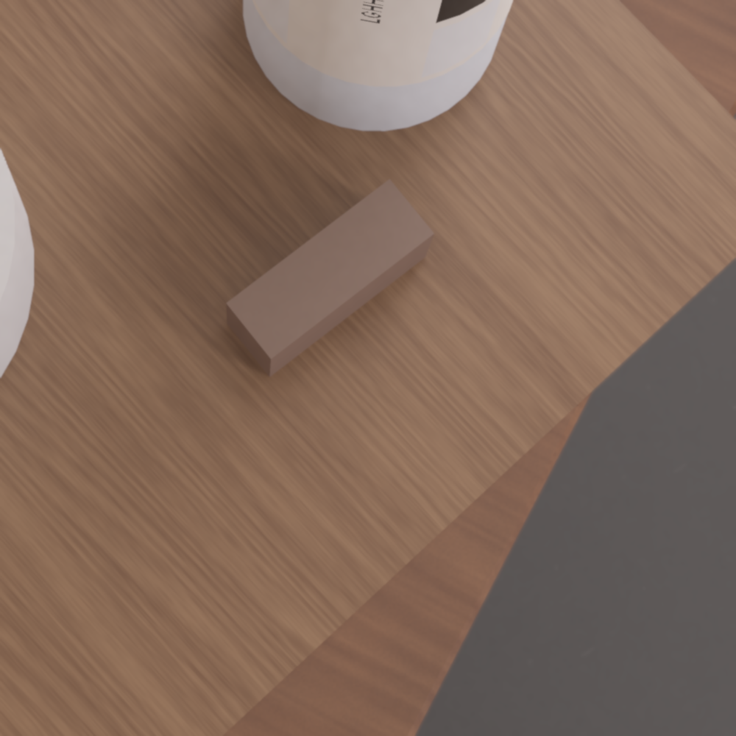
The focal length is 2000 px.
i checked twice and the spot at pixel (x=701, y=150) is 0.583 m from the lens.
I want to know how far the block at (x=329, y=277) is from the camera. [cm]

54.2cm

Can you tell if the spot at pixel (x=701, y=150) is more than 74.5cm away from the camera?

no

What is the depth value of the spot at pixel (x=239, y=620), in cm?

55cm

